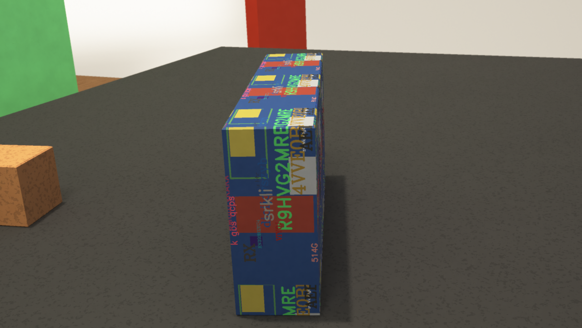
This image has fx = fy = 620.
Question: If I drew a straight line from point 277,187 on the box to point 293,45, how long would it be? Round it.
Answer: Approx. 2.52m

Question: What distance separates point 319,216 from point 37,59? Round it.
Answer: Approx. 0.97m

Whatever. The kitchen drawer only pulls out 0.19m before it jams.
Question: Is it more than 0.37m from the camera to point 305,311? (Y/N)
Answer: N

